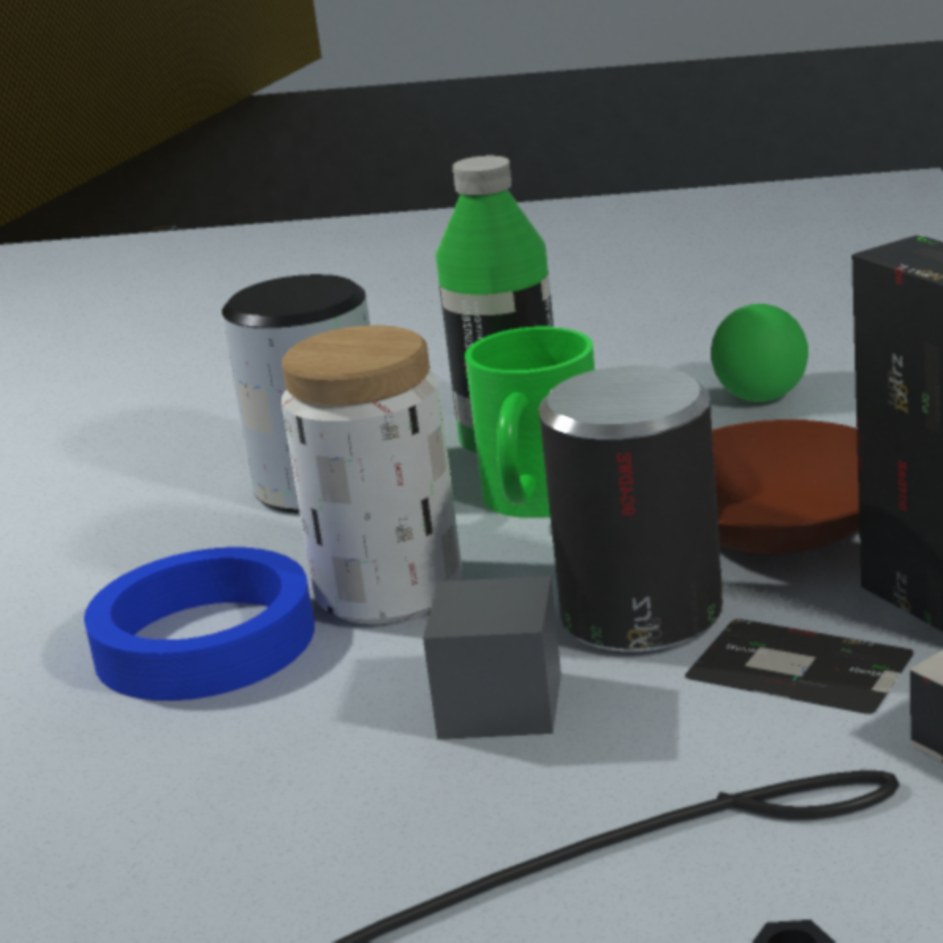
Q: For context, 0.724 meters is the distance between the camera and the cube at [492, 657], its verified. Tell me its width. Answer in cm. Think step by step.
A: Distance from the camera ~ 72.4 cm (as stated)
Edge pixels: (425, 661), (558, 654)
Size in the image = sqrt((558 - 425)**2 + (661 - 654)**2) = 133 px
Focal length ~ 1790 px
Actual size = distance from the camera * size in the image / focal length = 72.4 * 133 / 1790 = 5.4 cm
